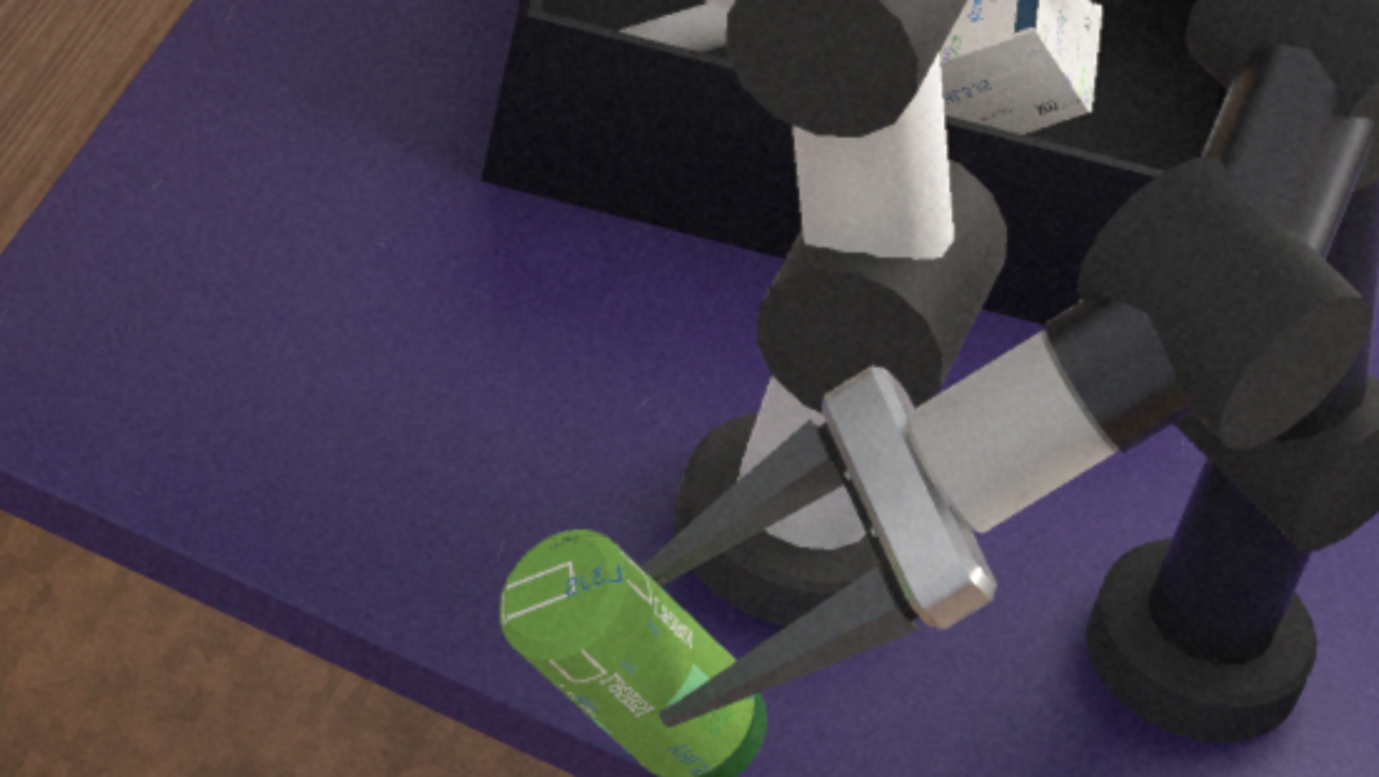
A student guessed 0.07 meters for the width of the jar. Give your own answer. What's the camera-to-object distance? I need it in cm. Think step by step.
True size ~ 6.1 cm
Edges: (587, 713), (683, 611)
Size in the image = sqrt((683 - 587)**2 + (713 - 611)**2) = 140 px
Focal length ~ 5890 px
Distance from the camera = focal length * true size / size in the image = 5890 * 6.1 / 140 = 256.6 cm
